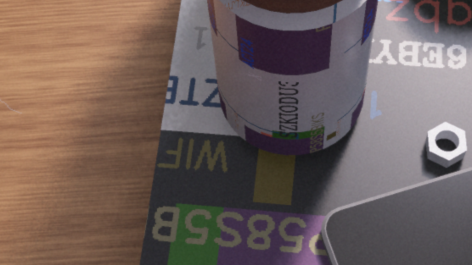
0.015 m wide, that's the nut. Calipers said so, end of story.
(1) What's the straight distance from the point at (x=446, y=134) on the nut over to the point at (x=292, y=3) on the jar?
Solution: about 0.113 m
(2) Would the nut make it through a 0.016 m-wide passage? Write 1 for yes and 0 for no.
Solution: 1
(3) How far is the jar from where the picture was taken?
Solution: about 0.284 m
